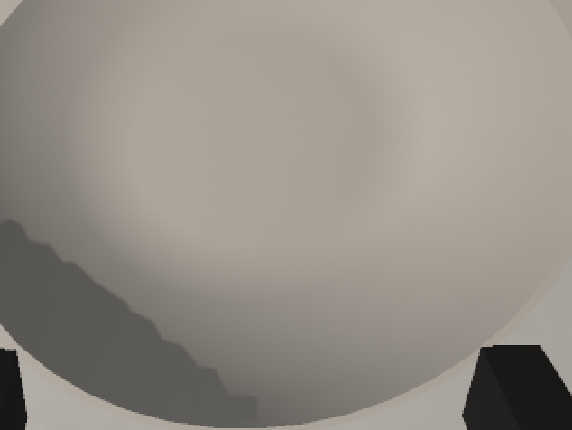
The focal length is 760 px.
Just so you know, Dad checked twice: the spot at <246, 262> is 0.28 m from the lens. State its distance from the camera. 0.28 m.
